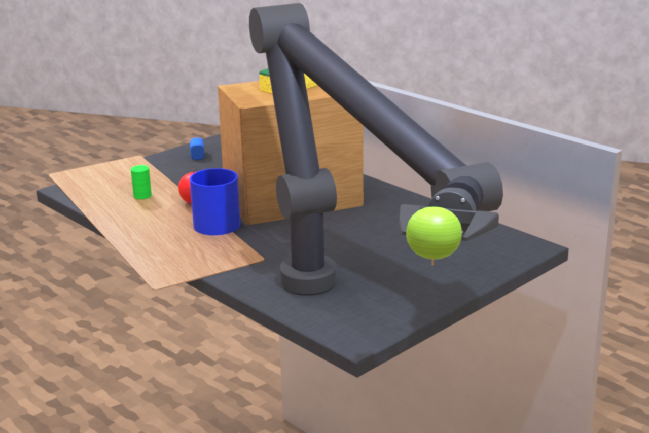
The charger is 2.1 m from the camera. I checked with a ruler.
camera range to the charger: 2.1 m.
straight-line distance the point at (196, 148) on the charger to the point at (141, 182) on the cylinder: 0.22 m.
